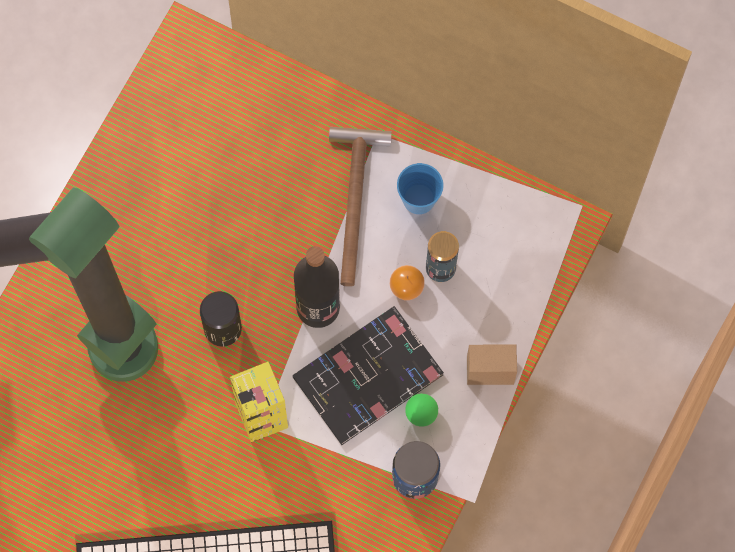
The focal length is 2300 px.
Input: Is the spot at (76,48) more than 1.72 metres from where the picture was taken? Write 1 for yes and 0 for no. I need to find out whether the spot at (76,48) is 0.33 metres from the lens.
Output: 1
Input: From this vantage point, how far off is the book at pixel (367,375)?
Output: 3.97 metres
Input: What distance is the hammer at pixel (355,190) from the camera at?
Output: 4.06 metres
